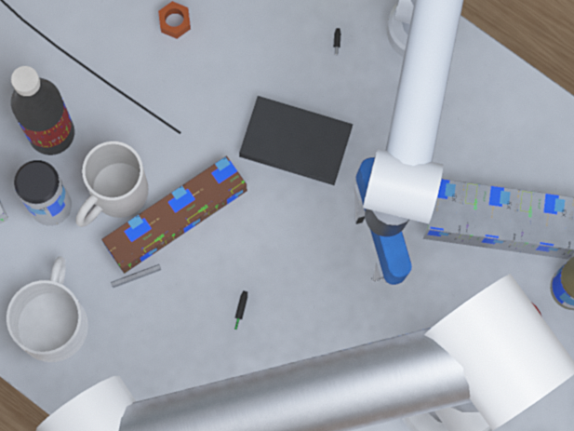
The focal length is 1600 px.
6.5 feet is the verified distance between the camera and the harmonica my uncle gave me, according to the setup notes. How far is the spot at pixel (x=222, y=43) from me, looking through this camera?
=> The distance from the camera to the spot at pixel (x=222, y=43) is 6.7 feet.
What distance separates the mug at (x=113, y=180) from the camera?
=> The camera depth at the mug at (x=113, y=180) is 6.5 feet.
